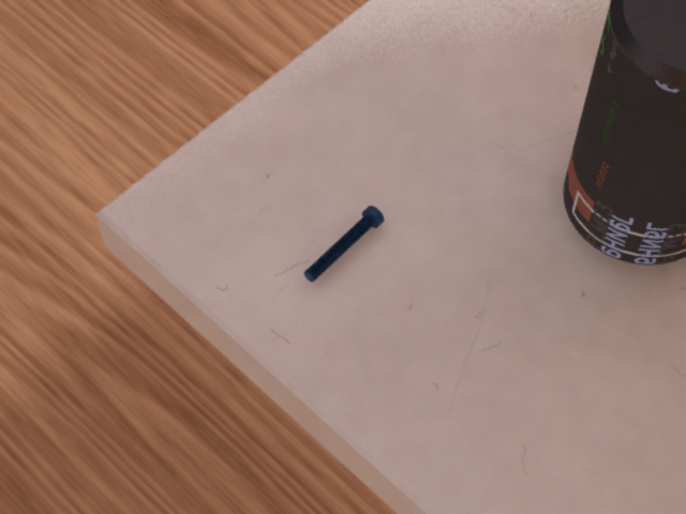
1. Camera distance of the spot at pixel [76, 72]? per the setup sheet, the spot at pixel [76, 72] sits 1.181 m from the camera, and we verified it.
1.181 m
